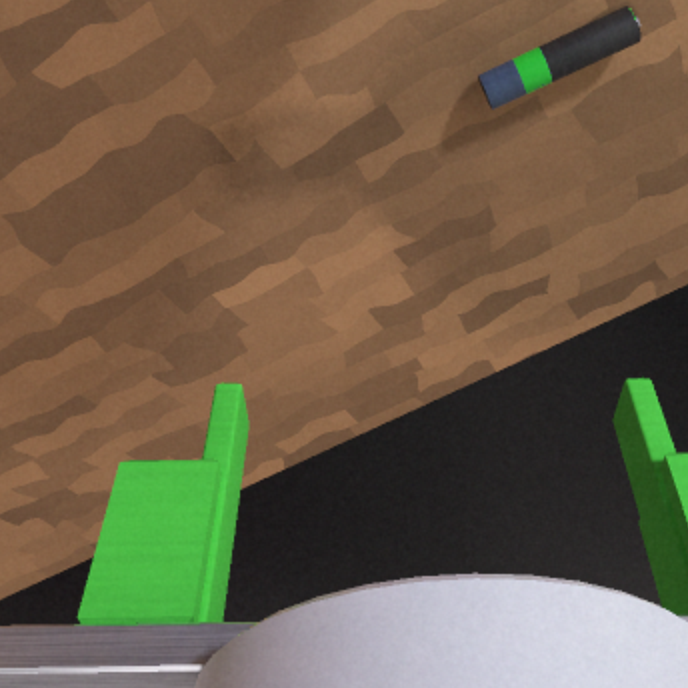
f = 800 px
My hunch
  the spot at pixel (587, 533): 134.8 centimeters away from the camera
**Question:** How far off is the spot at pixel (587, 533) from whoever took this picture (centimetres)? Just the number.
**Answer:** 184.8

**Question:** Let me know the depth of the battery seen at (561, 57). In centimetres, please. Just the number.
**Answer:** 21.3

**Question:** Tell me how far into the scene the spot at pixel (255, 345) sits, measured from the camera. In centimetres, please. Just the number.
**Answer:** 29.4

